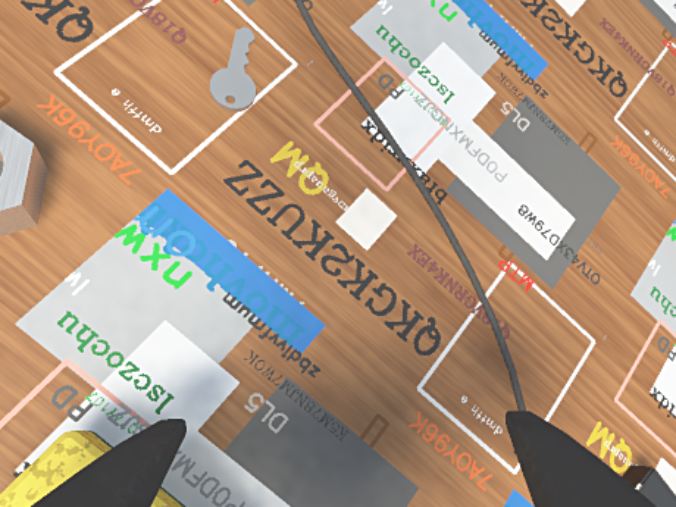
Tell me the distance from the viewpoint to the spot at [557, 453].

12.2 centimetres

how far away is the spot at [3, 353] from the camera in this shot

19.9 centimetres

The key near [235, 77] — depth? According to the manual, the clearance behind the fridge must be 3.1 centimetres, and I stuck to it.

24.8 centimetres

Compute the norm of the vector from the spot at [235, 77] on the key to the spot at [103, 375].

13.2 centimetres

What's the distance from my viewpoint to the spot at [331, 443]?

21.5 centimetres

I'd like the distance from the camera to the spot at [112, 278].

21.5 centimetres

